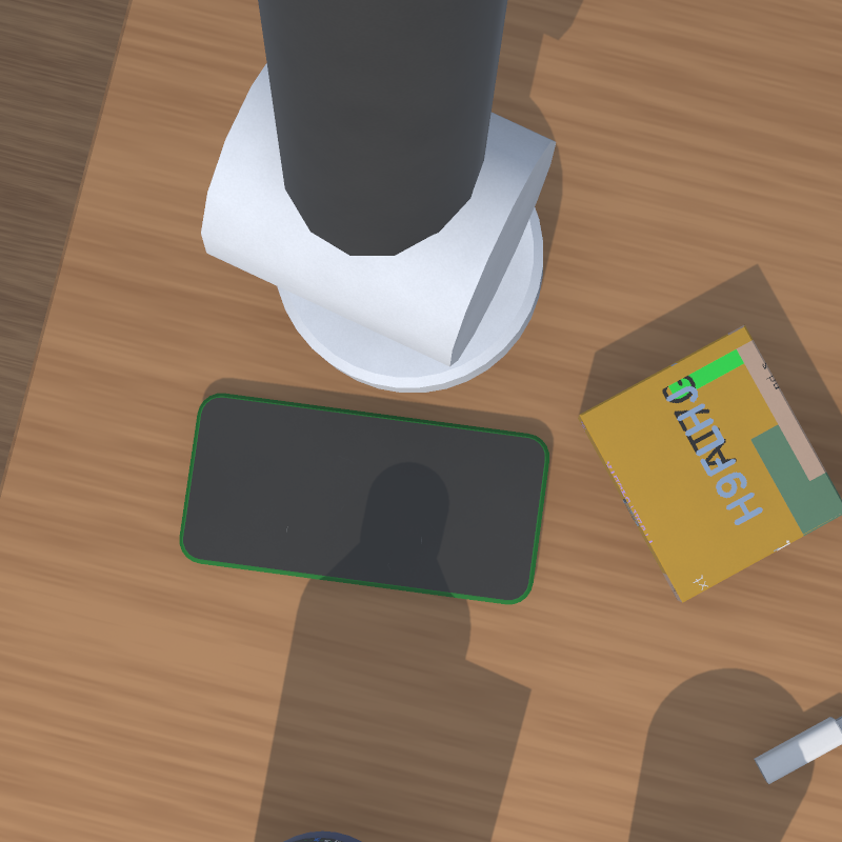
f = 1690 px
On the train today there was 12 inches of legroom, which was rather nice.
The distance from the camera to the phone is 28.2 inches.
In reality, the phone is 2.8 inches wide.
